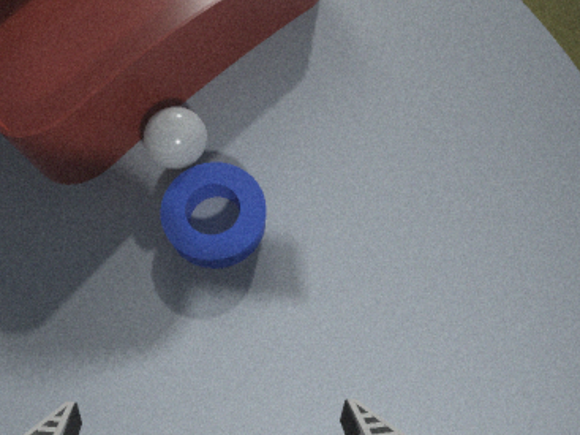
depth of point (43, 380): 0.2 metres.
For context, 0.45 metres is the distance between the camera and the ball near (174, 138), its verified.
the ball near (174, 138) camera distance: 0.45 metres.
